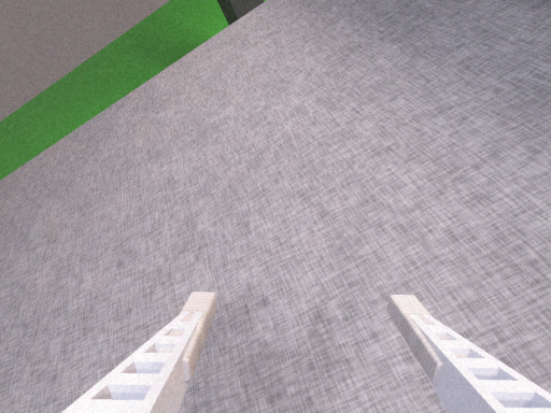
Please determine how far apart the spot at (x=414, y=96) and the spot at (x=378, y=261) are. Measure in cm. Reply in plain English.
Straight line: 19.4 cm.
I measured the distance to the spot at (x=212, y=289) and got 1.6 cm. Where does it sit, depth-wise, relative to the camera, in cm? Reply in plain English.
That 1.6 cm doesn't fit this picture. I'd estimate 23.8 cm.
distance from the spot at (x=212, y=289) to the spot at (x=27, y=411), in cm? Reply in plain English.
Around 25 cm.
